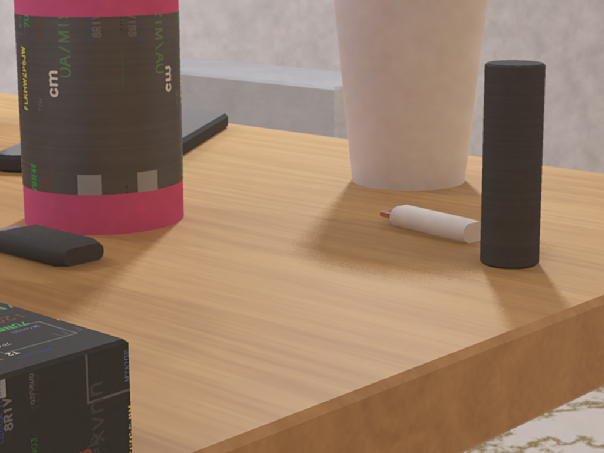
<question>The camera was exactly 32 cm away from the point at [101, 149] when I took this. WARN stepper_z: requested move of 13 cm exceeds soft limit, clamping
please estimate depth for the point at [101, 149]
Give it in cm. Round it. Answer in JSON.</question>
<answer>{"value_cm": 32}</answer>
